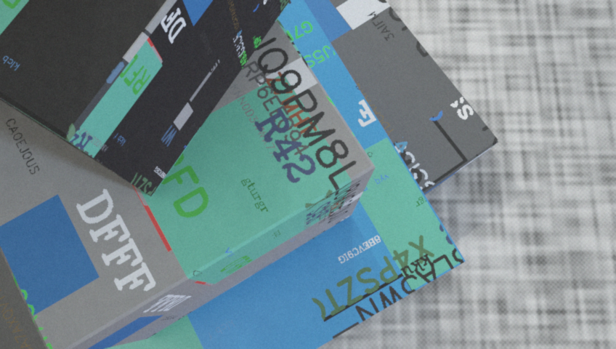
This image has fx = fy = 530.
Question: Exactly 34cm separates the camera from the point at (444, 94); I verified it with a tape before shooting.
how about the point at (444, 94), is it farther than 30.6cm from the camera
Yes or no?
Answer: Yes.

